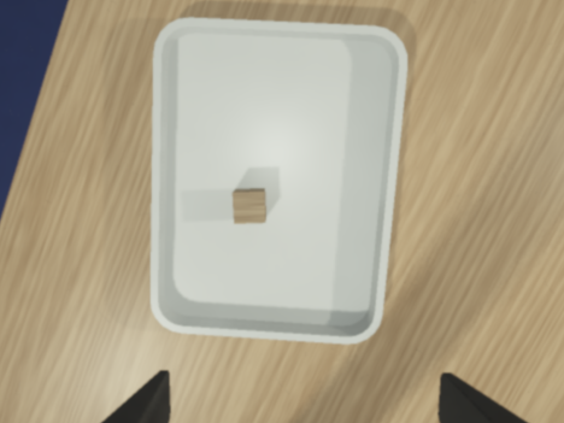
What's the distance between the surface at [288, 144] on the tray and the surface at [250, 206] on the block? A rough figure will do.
around 6 centimetres
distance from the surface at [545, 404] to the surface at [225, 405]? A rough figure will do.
around 29 centimetres
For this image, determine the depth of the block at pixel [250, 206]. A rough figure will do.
around 35 centimetres
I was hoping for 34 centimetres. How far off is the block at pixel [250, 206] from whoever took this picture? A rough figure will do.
around 35 centimetres
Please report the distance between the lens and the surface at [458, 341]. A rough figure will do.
around 40 centimetres
